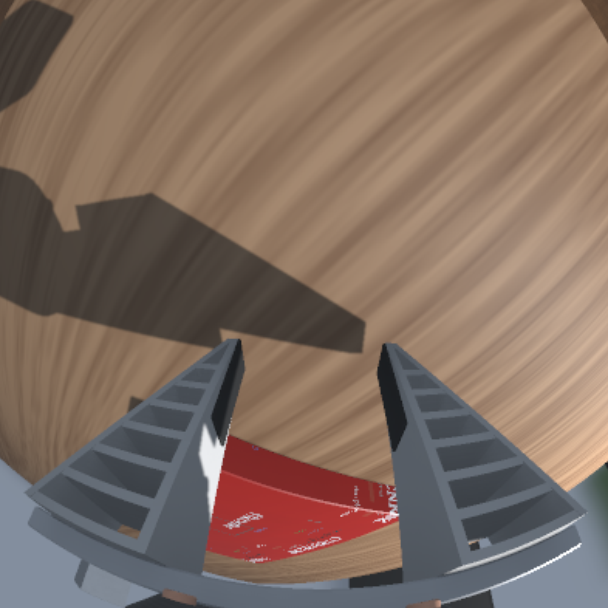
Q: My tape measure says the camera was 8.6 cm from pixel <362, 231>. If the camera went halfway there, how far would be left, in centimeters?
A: 4.3
